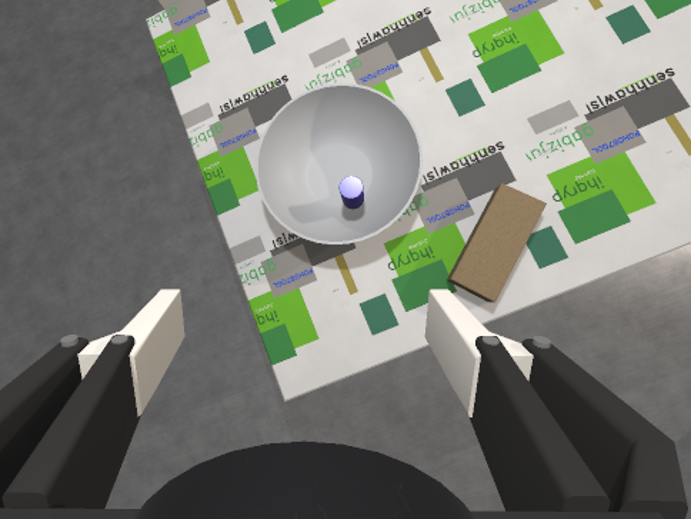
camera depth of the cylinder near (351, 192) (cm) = 42.4
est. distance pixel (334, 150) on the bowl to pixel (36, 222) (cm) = 130.5
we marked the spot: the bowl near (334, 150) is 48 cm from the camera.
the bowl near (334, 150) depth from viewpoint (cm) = 48
